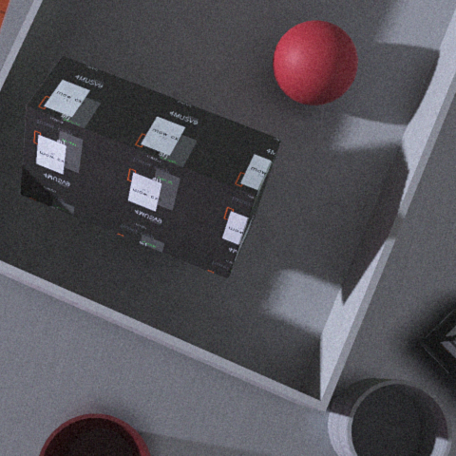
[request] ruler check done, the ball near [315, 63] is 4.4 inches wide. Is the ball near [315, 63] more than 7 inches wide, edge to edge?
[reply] No.
